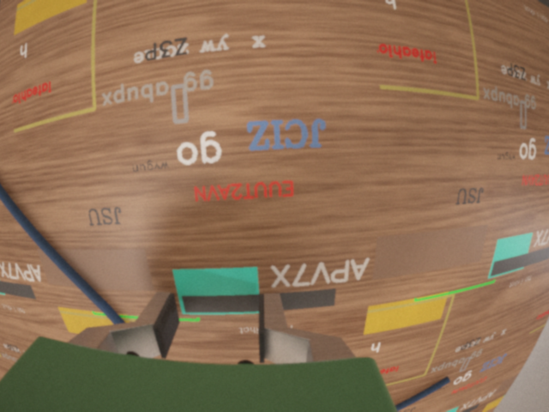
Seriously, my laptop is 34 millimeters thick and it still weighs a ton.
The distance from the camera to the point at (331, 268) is 128 millimeters.
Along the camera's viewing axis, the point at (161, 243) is 120 millimeters out.
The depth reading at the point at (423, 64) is 104 millimeters.
